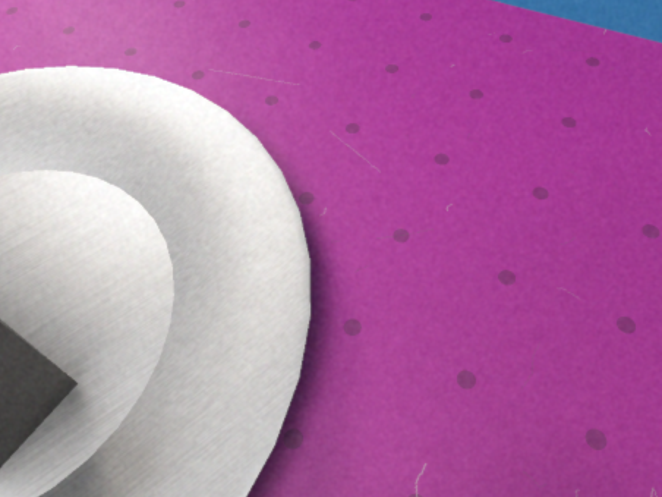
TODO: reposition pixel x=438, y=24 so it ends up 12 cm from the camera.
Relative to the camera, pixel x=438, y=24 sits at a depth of 30.7 cm.
